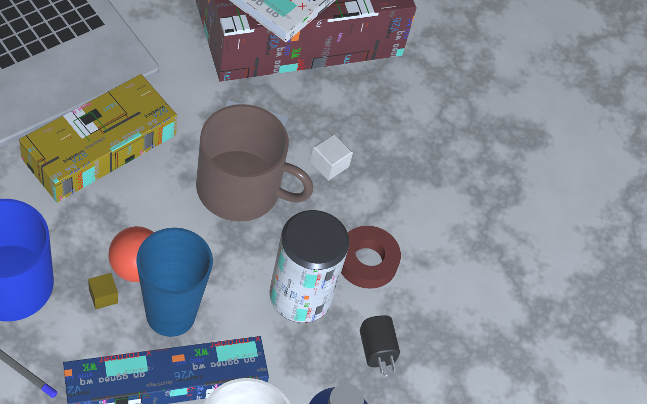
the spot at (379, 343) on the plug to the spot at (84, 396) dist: 29 cm
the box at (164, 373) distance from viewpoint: 120 cm
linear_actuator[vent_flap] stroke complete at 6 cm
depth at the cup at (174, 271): 125 cm
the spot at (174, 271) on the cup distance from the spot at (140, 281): 7 cm
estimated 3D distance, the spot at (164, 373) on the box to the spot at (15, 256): 21 cm
